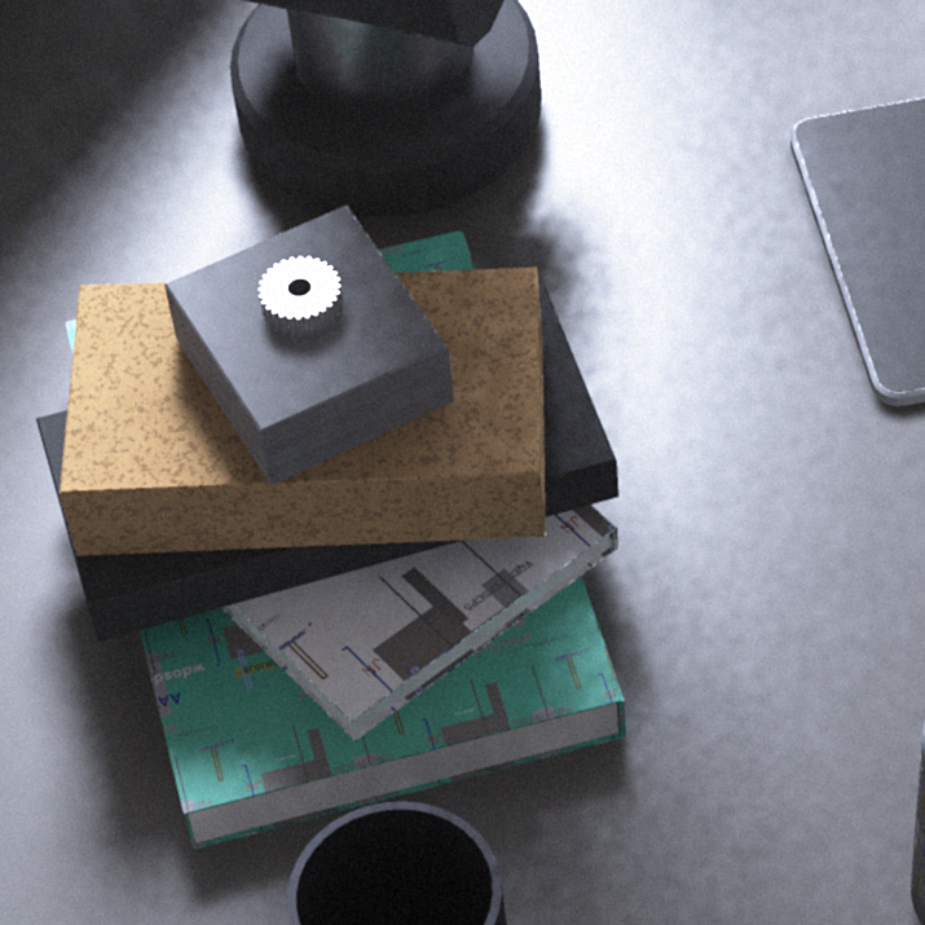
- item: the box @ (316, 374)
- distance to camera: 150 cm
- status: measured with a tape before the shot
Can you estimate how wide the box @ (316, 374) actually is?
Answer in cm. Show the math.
Depth ≈ 150.0 cm (your figure)
Opposite edges: (208, 389), (410, 296)
Apparent size = √((410 - 208)² + (389 - 296)²) = 222 px
Focal length ≈ 3240 px
True size = depth × apparent size / focal length = 150.0 × 222 / 3240 = 10.3 cm
